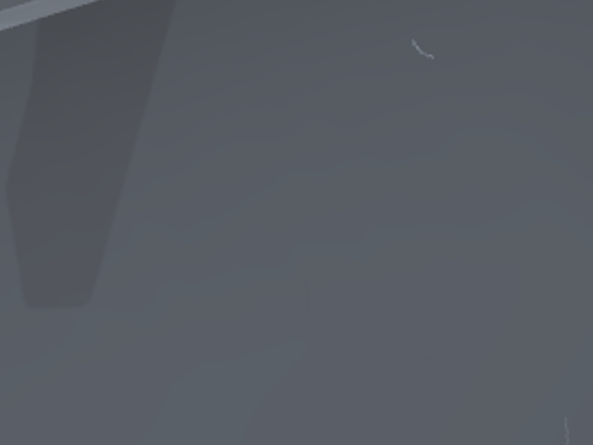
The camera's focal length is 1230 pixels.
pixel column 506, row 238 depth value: 13.2 cm.
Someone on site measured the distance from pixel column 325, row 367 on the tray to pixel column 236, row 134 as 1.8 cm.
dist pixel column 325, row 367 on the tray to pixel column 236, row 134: 1.8 cm.
